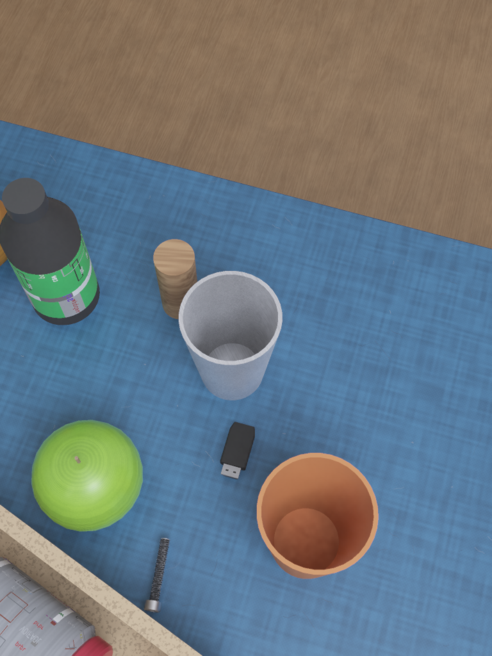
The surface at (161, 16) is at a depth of 1.679 m.
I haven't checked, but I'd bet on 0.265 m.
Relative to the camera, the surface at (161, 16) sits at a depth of 1.679 m.
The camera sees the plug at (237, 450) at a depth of 0.673 m.
